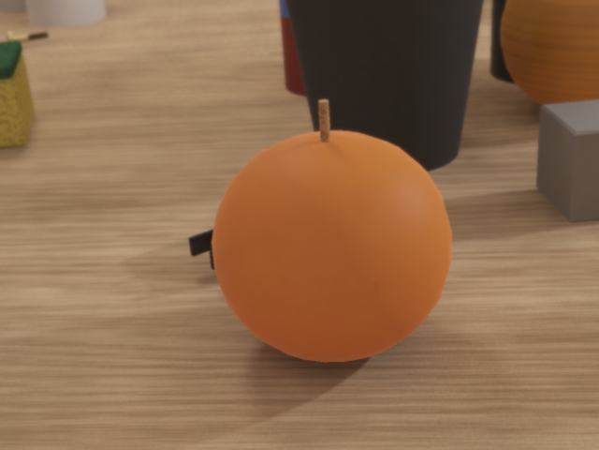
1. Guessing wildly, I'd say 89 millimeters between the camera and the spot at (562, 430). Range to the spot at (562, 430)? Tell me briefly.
It's roughly 195 millimeters from the lens.
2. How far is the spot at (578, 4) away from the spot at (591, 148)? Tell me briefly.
About 97 millimeters, straight-line.
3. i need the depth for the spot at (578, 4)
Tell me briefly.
Close to 351 millimeters.
